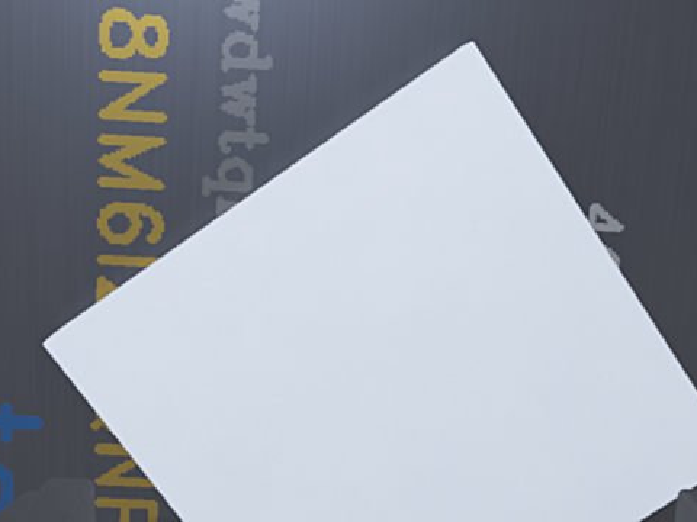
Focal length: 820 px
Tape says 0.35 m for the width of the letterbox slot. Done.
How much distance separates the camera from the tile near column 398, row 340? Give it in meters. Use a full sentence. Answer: The camera sees the tile near column 398, row 340 at a depth of 0.157 m.
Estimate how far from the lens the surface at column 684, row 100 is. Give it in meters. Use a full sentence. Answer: The z-distance from the camera to the surface at column 684, row 100 is 0.161 m.
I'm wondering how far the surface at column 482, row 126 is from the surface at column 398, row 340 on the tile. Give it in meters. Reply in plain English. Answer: Straight-line distance, the surface at column 398, row 340 on the tile to the surface at column 482, row 126: 0.043 m.
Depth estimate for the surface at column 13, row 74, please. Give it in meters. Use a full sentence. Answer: The depth of the surface at column 13, row 74 is 0.152 m.
